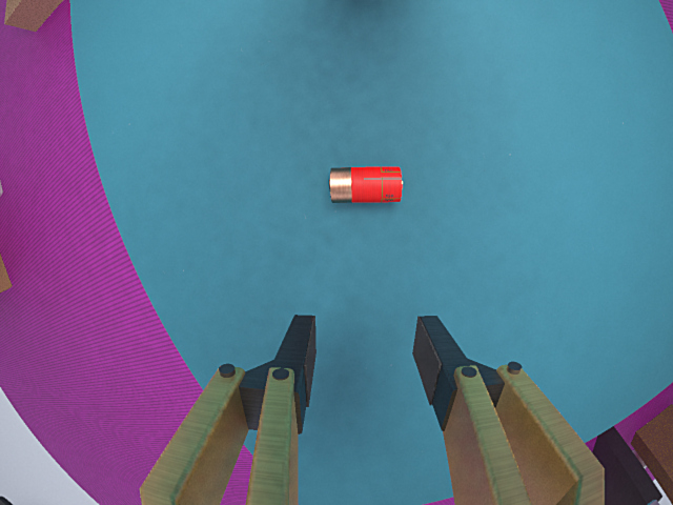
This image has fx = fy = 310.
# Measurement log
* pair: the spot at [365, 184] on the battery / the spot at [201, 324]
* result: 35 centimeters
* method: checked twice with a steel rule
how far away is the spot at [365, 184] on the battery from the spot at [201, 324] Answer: 35 centimeters.
